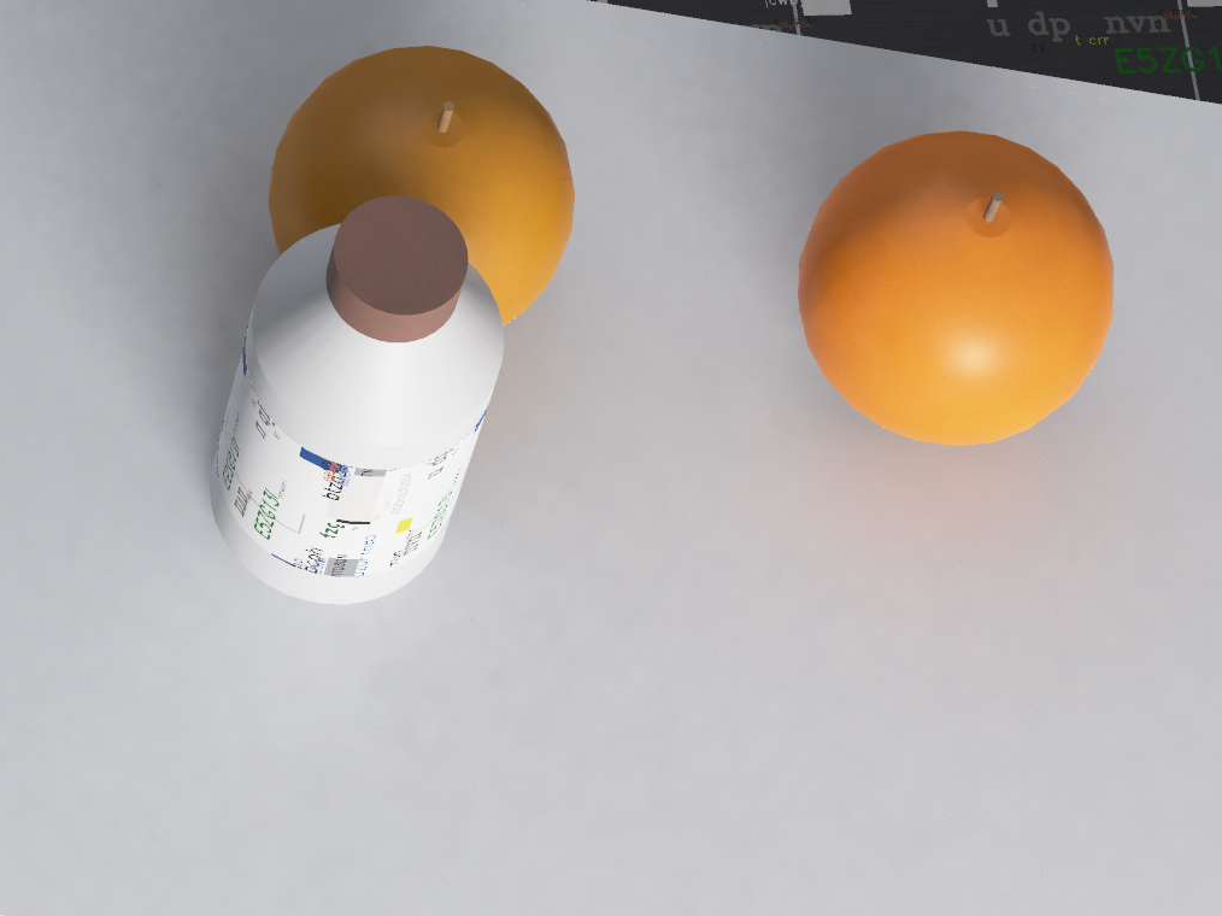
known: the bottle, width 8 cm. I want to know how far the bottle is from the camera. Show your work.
Physical size = 8.0 cm, as given
Opposite edges: (239, 361), (477, 436)
Apparent size = sqrt((477 - 239)**2 + (436 - 361)**2) = 250 px
Focal length ~ 6250 px
Depth = focal length * physical size / apparent size = 6250 * 8.0 / 250 = 200.0 cm
